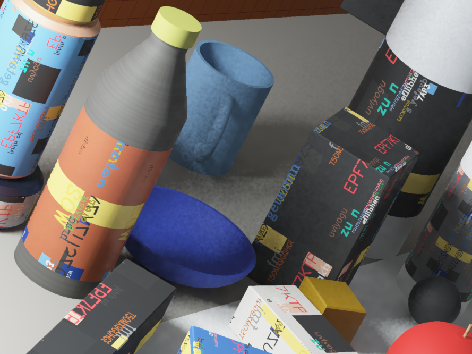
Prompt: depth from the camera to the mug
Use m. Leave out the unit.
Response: 1.88

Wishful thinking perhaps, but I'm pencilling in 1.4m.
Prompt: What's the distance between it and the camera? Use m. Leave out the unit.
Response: 1.88

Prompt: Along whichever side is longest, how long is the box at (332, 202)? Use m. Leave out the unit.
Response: 0.13

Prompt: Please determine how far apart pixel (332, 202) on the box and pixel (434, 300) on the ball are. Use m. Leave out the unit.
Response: 0.13

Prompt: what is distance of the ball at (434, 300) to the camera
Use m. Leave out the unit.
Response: 1.86

